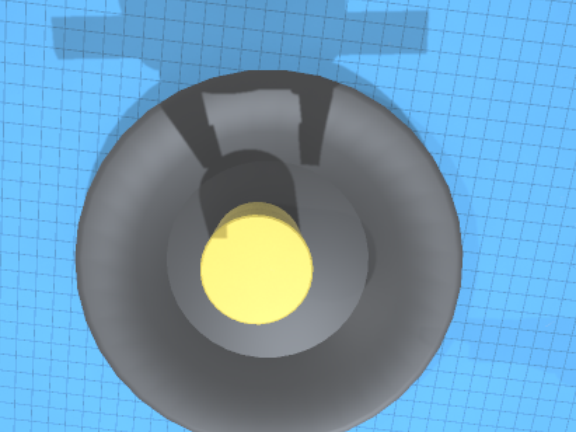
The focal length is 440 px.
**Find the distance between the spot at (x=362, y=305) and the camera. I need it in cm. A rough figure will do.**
21

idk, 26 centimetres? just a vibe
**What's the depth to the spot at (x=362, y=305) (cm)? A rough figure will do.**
21

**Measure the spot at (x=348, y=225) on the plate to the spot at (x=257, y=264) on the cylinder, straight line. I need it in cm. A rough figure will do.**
6

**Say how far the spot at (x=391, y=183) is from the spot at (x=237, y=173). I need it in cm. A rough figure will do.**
7

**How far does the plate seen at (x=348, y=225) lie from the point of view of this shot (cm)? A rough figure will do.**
20

